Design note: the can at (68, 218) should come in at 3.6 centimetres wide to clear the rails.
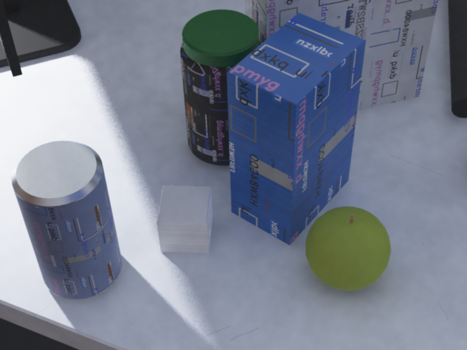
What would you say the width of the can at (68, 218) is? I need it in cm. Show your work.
Depth ≈ 58.9 cm
Opposite edges: (27, 229), (111, 210)
Size in the image = √((111 − 27)² + (229 − 210)²) = 86 px
Focal length ≈ 790 px
True size = depth × size in the image / focal length = 58.9 × 86 / 790 = 6.4 cm
